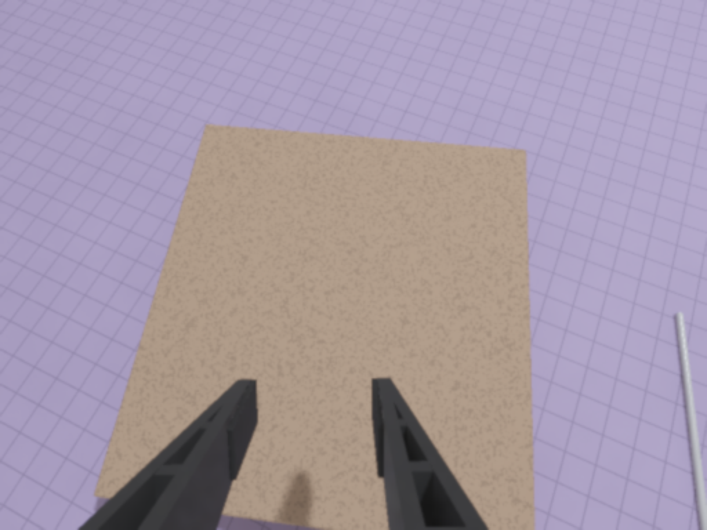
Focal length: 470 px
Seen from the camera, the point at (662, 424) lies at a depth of 22.4 centimetres.
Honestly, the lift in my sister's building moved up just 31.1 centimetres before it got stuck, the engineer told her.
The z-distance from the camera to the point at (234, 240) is 24.3 centimetres.
